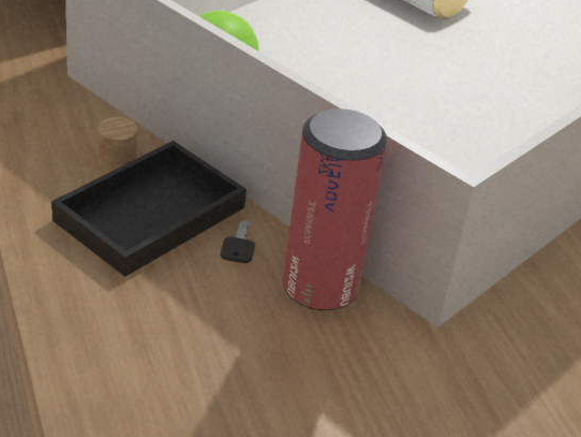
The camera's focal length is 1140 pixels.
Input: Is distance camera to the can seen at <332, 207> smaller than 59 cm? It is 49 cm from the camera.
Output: Yes
